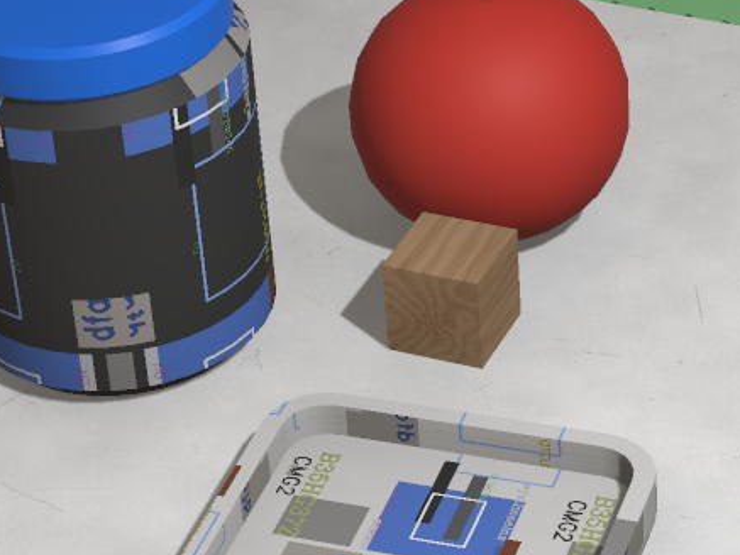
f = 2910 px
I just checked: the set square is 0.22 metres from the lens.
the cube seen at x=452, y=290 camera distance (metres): 0.74
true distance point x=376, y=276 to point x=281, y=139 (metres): 0.08
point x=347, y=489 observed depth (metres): 0.71
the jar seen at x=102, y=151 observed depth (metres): 0.7
